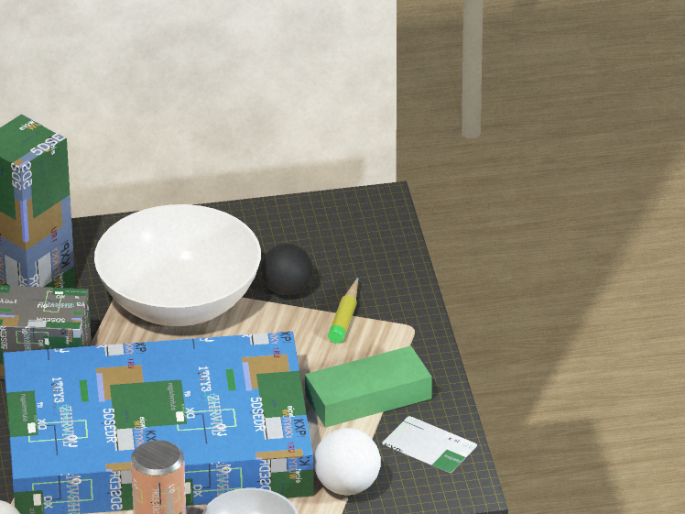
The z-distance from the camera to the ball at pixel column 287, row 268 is 461 centimetres.
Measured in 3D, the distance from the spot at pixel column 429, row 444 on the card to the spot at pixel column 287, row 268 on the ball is 29 centimetres.
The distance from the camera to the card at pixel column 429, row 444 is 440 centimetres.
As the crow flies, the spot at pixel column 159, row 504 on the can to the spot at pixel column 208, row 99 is 73 centimetres.
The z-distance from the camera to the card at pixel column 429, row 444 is 440 centimetres.
